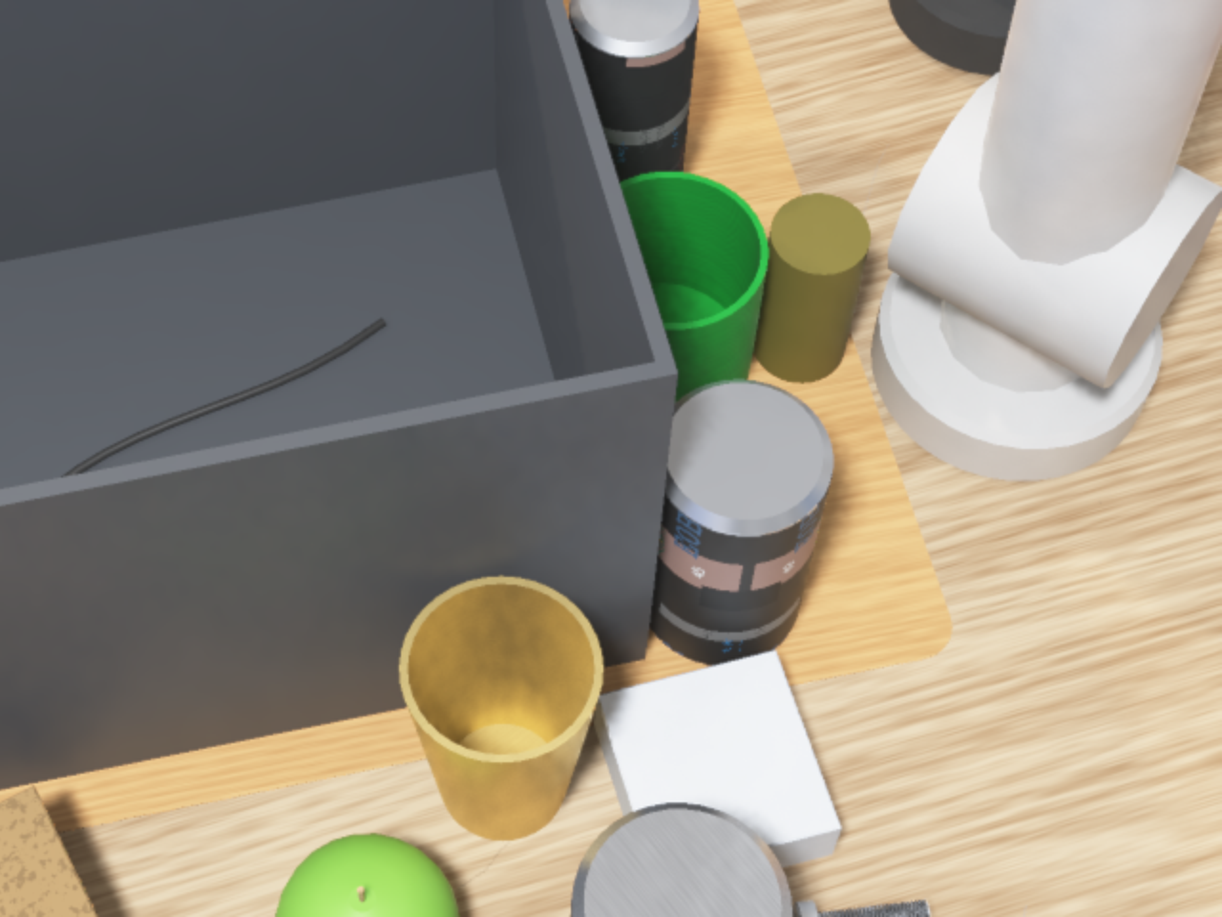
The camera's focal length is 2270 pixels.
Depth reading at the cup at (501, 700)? 89.5cm
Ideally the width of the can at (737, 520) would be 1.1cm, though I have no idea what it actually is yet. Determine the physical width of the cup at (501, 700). 7cm
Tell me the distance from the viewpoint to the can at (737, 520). 81.9cm
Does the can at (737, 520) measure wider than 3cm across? Yes
